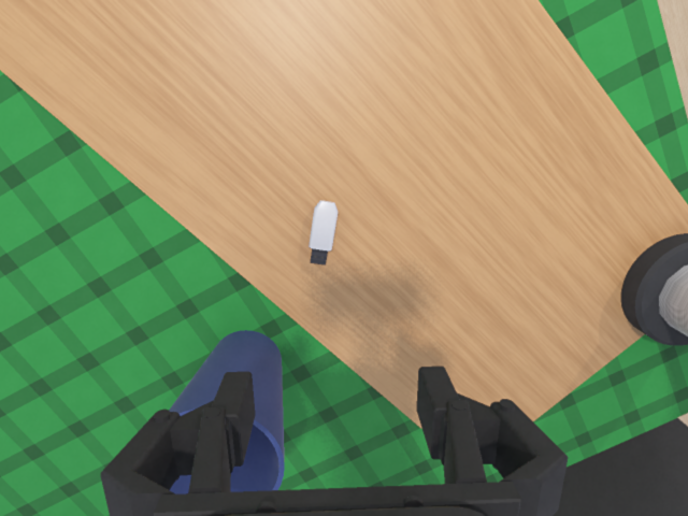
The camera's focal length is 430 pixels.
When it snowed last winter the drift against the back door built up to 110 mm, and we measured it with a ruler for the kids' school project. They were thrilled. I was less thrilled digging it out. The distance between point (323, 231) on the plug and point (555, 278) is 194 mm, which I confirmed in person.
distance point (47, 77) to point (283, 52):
158 mm
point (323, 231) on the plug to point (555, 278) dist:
194 mm
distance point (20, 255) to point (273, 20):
253 mm
